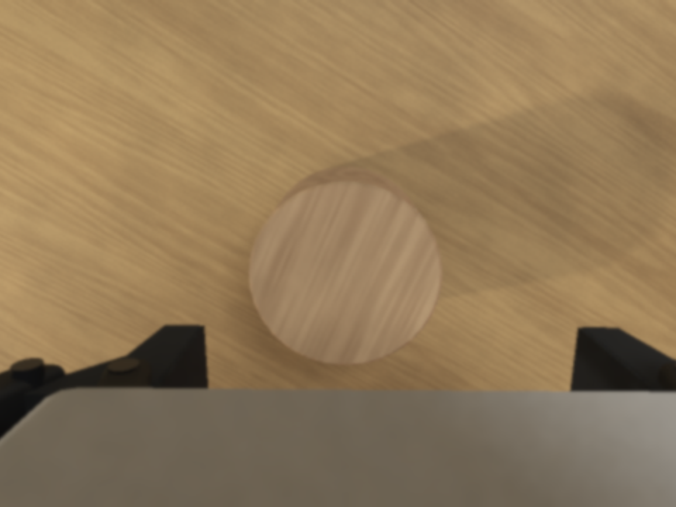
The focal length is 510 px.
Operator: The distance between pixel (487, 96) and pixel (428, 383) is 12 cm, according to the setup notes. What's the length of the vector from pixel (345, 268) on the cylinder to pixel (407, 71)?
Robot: 7.9 cm
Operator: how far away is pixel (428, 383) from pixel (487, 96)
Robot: 12 cm
